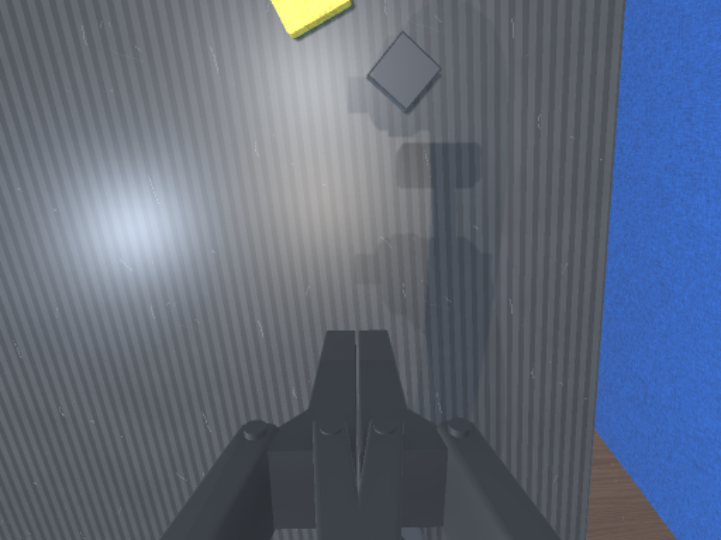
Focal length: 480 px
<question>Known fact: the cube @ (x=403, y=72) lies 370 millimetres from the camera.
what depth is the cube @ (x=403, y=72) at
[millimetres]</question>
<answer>370 millimetres.</answer>
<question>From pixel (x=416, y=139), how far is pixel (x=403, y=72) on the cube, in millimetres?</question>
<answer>I get 69 millimetres.</answer>
